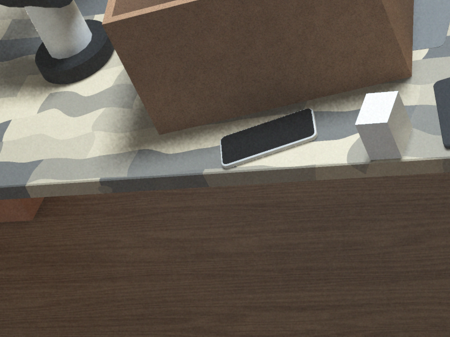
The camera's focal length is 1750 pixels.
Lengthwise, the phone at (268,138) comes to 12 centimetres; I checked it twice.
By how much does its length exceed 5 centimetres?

It works out to 7 centimetres.

